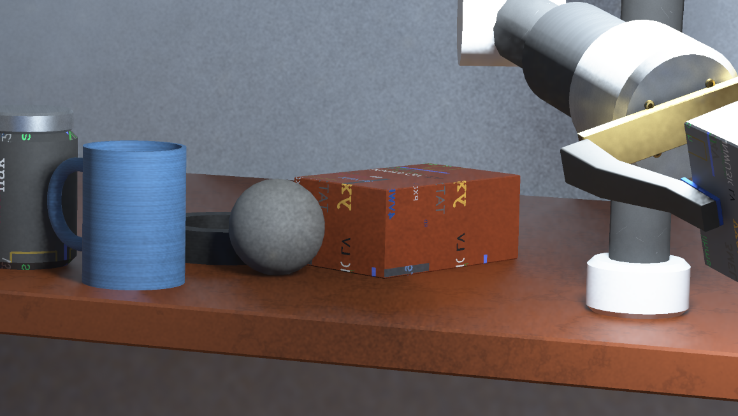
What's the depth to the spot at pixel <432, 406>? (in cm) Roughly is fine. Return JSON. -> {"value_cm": 228}
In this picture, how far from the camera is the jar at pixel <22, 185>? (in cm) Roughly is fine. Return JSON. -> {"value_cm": 171}
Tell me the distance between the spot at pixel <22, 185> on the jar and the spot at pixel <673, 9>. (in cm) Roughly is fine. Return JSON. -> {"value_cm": 48}
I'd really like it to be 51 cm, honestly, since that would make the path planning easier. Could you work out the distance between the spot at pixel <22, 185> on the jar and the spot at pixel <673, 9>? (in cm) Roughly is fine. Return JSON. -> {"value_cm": 48}
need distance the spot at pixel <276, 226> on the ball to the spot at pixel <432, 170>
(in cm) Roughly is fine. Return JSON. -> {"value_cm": 19}
